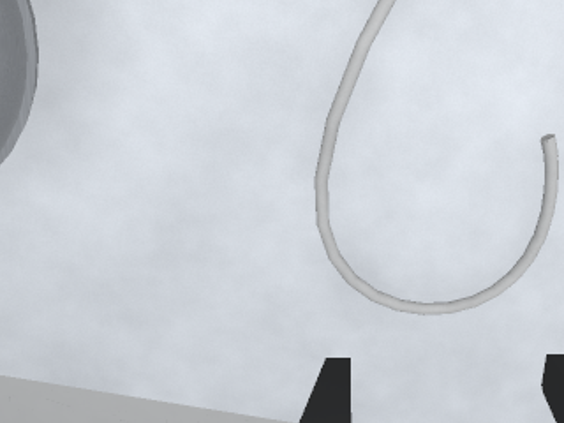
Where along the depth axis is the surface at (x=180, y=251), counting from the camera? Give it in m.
0.272
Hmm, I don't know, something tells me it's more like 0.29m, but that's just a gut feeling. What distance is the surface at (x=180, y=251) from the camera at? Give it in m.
0.272
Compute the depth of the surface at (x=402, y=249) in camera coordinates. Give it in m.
0.261
